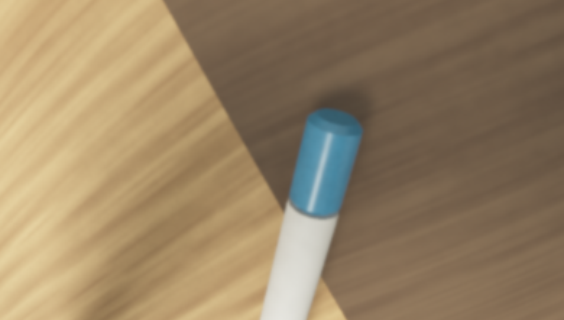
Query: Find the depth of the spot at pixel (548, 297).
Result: About 8.6 cm.
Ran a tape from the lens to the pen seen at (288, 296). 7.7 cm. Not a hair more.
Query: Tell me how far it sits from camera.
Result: 7.7 cm.
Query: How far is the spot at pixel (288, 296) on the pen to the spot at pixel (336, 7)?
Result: About 4.4 cm.
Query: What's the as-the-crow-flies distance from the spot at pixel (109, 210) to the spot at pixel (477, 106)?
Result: About 6.1 cm.
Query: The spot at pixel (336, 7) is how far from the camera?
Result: About 6.5 cm.
